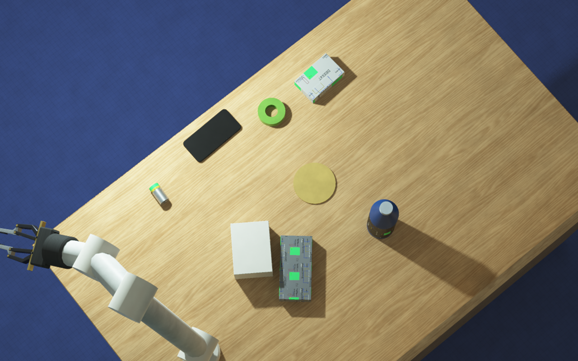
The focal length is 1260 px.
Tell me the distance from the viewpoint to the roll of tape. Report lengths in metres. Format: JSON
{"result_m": 3.13}
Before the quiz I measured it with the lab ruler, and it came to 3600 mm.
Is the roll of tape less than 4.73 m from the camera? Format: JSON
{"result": true}
